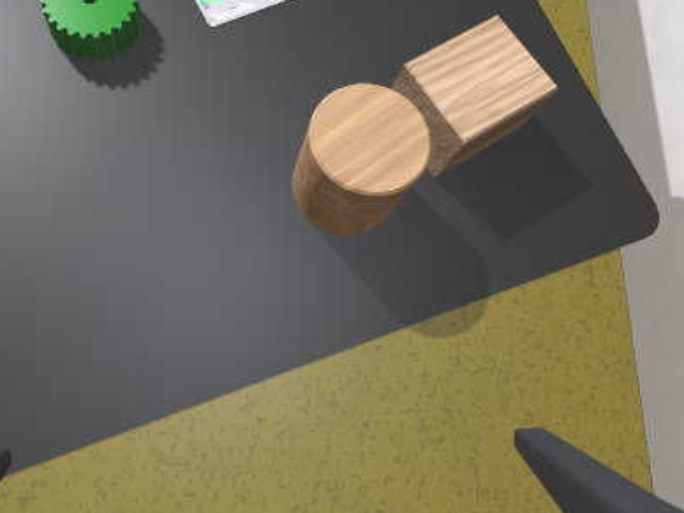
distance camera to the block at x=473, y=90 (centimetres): 32.9
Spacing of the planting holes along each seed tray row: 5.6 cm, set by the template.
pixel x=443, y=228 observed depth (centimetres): 35.4
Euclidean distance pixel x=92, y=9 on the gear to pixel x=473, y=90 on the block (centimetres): 20.9
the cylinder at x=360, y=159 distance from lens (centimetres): 28.6
